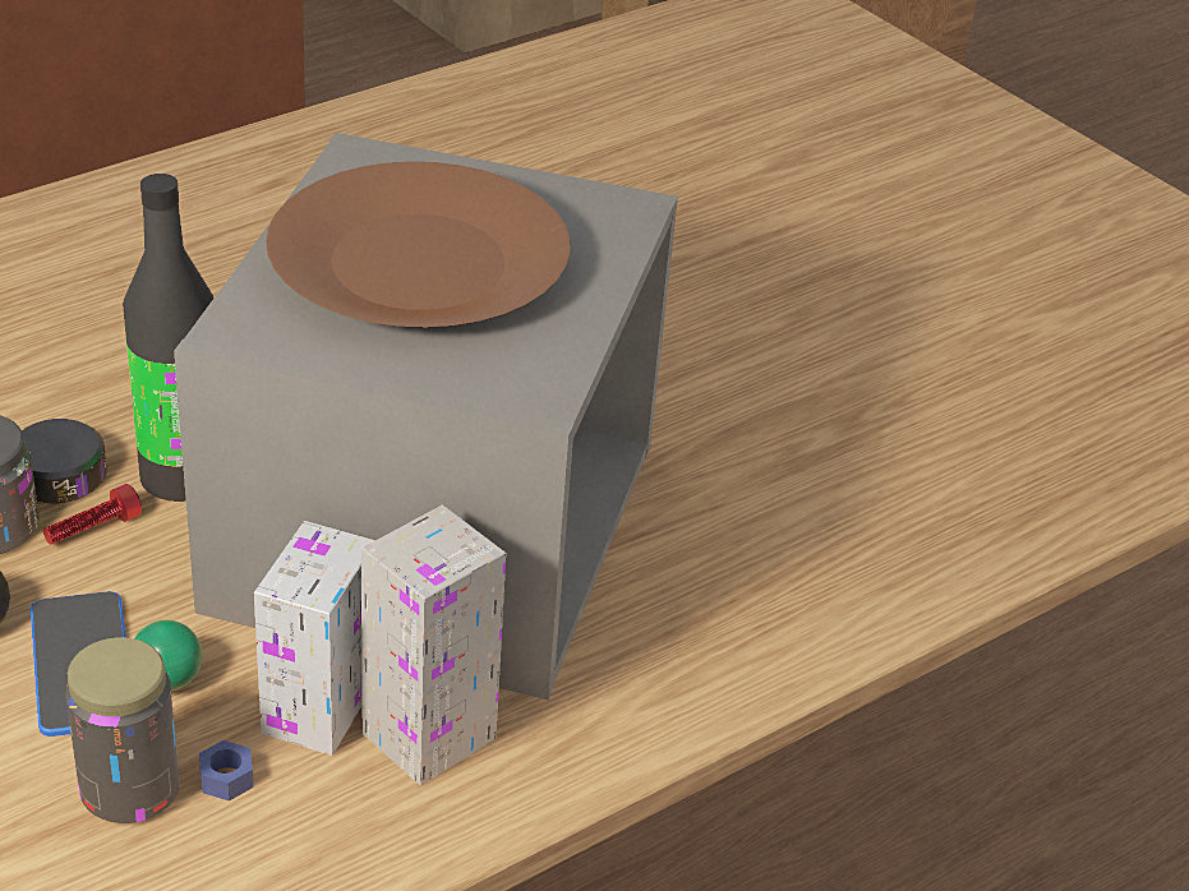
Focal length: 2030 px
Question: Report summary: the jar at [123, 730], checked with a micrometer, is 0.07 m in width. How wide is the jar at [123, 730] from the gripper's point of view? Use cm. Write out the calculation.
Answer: True size ≈ 7.0 cm (your figure)
So the width is 7.0 cm.
